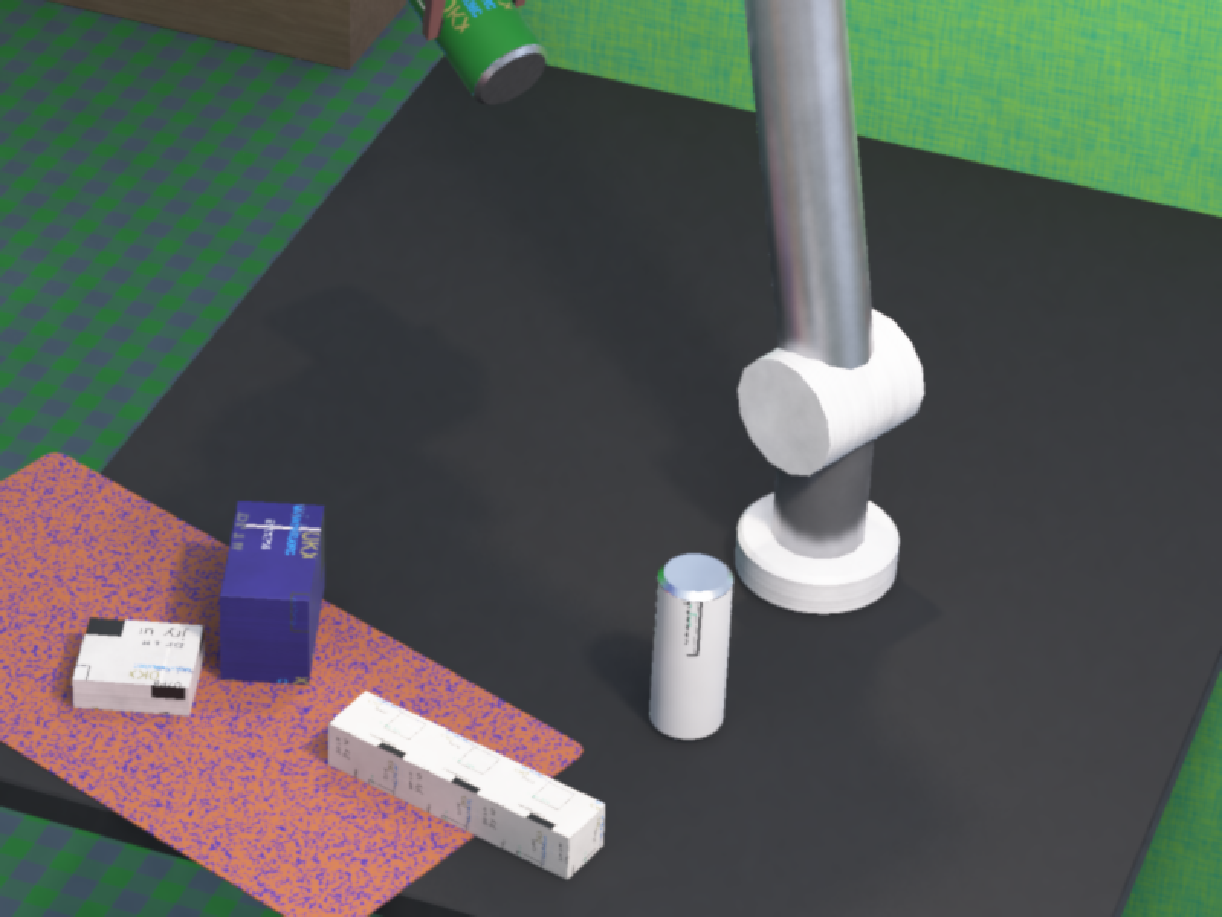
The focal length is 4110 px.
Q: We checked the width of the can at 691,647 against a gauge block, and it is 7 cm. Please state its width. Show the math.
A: True span = 7.0 cm (as stated)
So the width is 7.0 cm.
